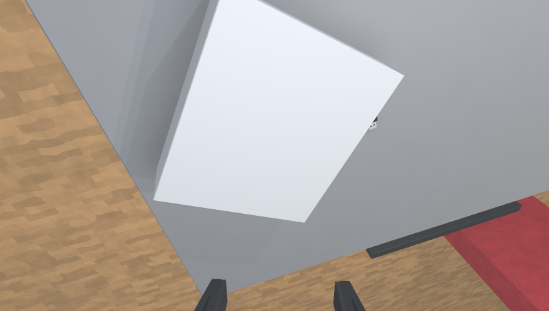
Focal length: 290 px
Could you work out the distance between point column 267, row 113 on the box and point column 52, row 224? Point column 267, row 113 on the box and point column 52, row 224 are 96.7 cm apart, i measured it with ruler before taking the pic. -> I get 96.7 cm.
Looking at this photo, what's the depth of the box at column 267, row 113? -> Depth: 21.7 cm.
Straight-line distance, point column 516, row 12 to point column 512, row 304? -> 109.5 cm
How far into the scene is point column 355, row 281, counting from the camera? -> Depth: 156.7 cm.
